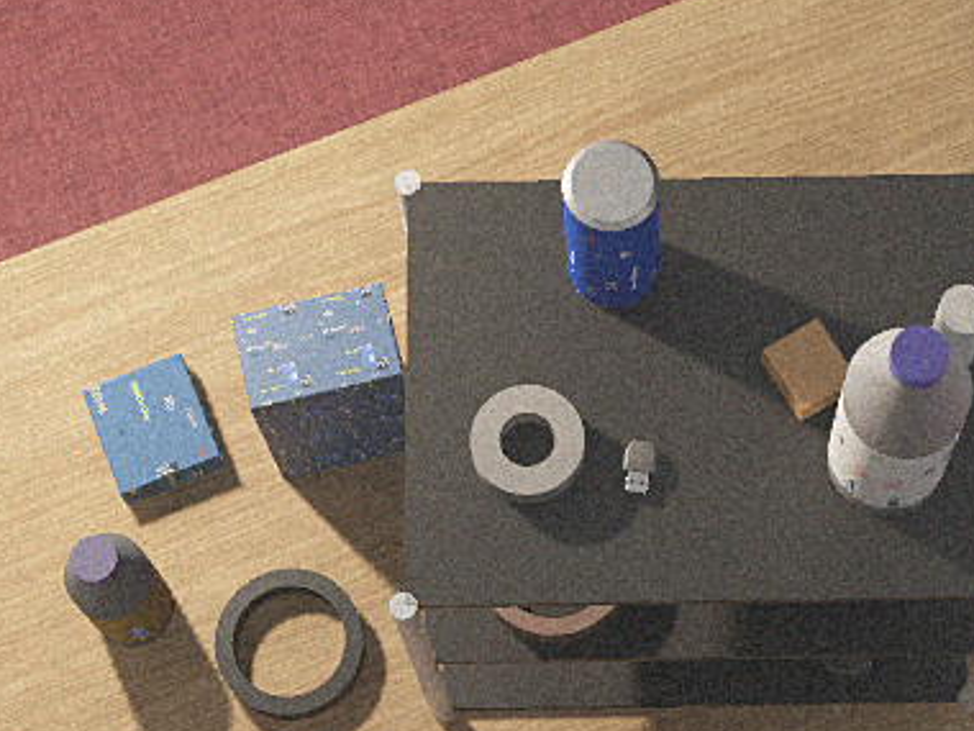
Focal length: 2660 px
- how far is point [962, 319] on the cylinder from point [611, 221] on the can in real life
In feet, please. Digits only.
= 0.7
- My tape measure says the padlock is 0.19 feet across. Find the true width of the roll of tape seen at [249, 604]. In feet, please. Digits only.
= 0.3
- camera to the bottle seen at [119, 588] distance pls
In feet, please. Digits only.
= 5.6
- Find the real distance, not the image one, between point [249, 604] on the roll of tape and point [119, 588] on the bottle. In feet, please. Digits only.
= 0.4
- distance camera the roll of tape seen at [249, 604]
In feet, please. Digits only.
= 5.9
